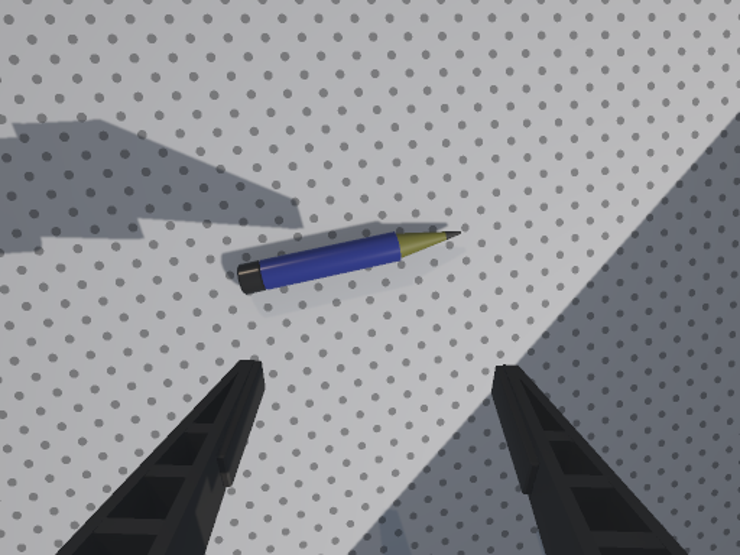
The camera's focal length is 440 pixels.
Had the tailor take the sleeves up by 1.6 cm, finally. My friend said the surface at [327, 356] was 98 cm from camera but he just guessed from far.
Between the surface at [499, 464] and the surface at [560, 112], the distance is 20 cm.
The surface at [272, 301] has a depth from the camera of 22 cm.
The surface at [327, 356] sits 23 cm from the camera.
